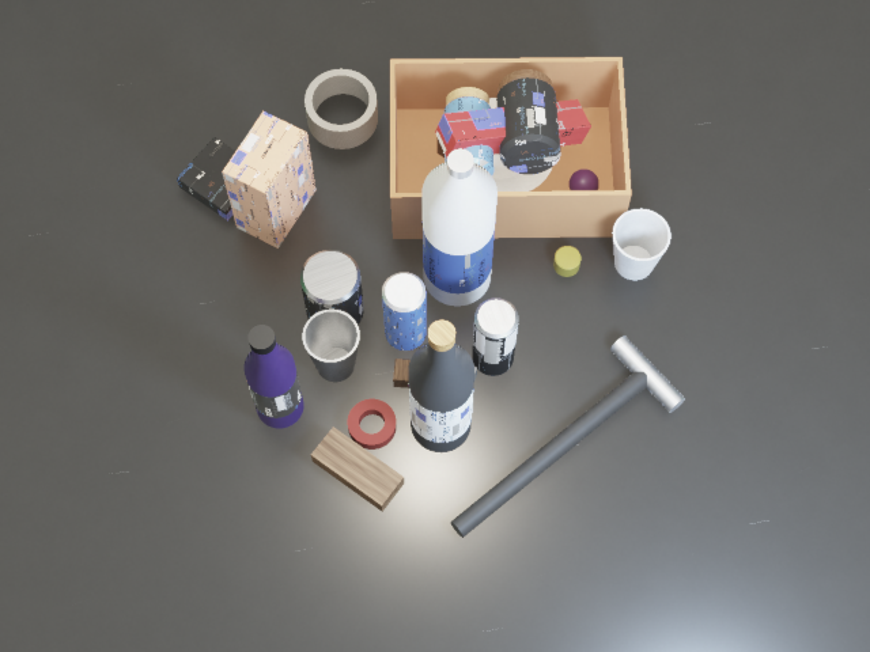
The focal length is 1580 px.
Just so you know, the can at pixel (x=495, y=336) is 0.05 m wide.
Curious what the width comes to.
0.05 m wide.
